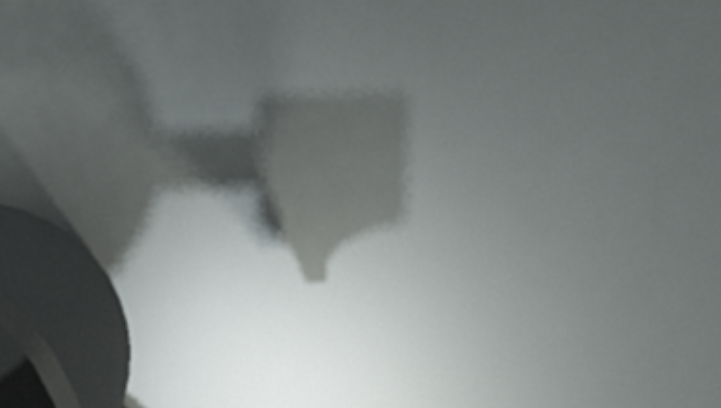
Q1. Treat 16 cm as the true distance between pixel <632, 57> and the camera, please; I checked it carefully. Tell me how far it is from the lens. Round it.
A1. 16 cm.

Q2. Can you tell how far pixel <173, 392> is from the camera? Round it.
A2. Approx. 14 cm.

